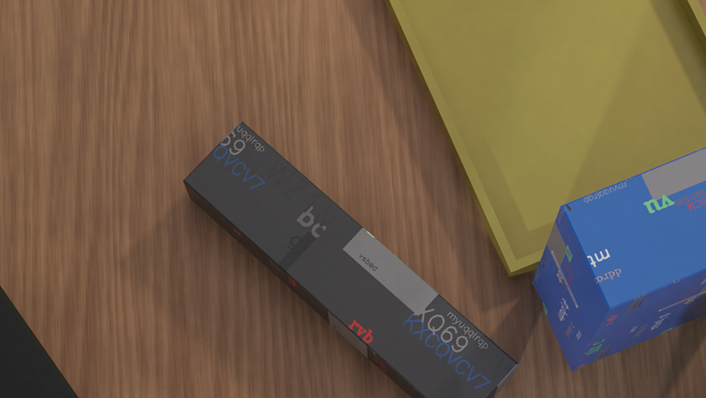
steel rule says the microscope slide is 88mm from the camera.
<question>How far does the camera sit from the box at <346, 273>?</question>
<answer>927mm</answer>
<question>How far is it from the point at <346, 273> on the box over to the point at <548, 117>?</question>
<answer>158mm</answer>
